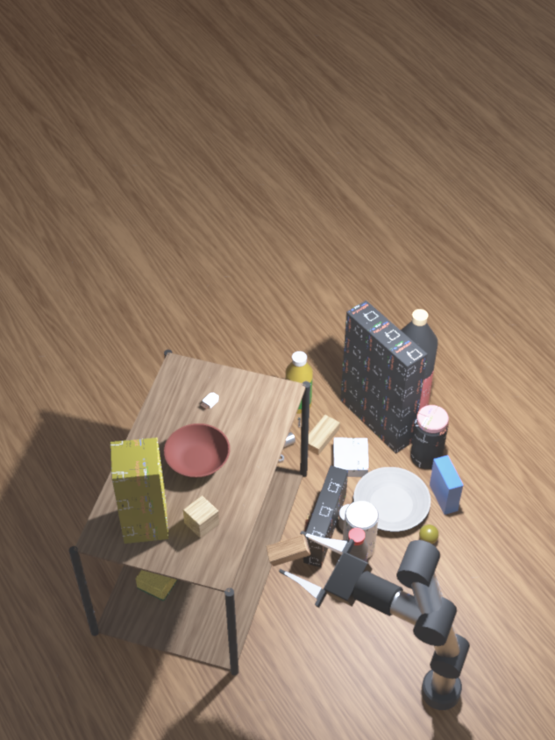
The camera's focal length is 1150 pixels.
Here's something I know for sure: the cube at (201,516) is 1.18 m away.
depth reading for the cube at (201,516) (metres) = 1.18
